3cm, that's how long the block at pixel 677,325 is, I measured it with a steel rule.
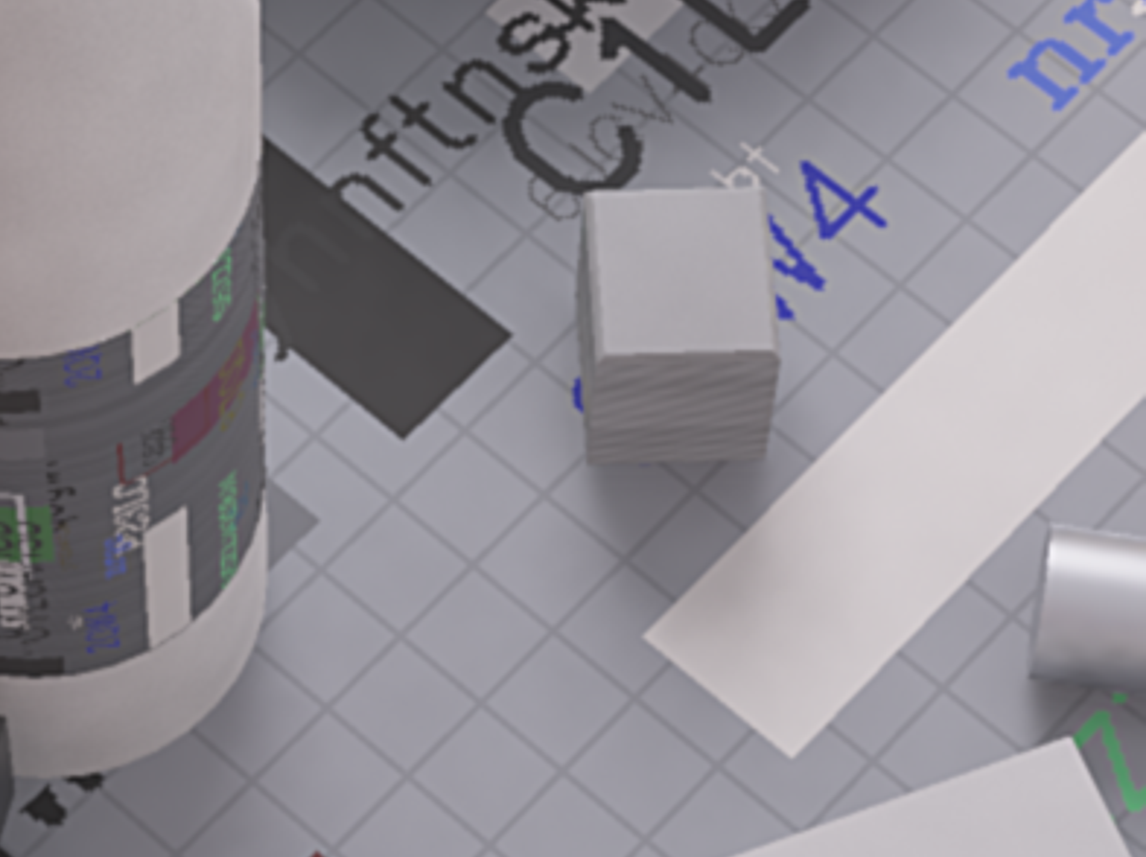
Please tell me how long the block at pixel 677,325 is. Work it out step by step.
True span = 3.0 cm, as given
No estimate is needed, so the answer is 3.0 cm.
